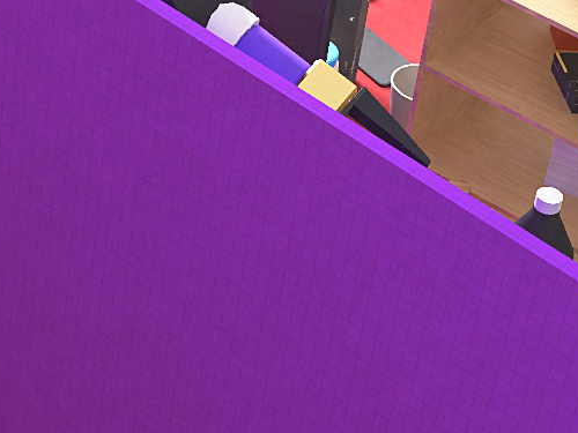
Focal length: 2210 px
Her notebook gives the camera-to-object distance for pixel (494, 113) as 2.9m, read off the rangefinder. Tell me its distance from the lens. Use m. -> 2.9m
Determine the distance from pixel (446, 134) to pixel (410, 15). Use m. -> 0.52m
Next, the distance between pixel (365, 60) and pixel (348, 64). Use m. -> 0.13m
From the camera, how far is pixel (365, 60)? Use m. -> 3.21m
